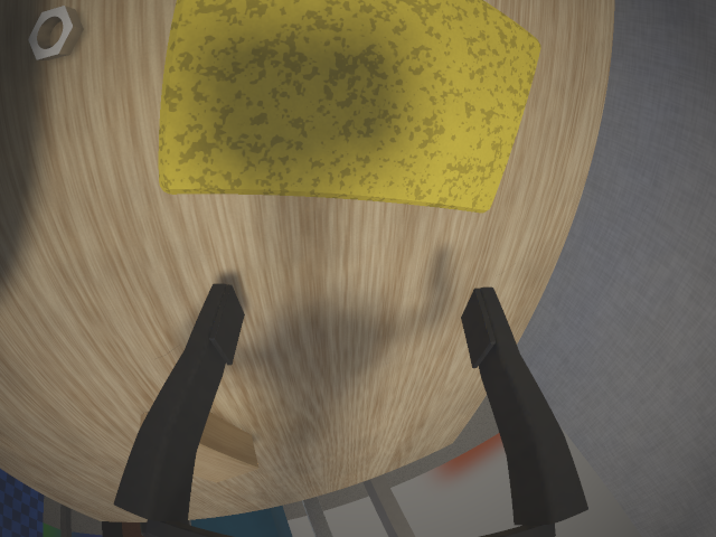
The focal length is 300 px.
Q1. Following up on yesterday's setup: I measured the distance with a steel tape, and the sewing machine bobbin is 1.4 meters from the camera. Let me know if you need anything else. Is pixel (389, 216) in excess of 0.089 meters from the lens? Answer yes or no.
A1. Yes

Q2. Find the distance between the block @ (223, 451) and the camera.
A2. 0.148 meters

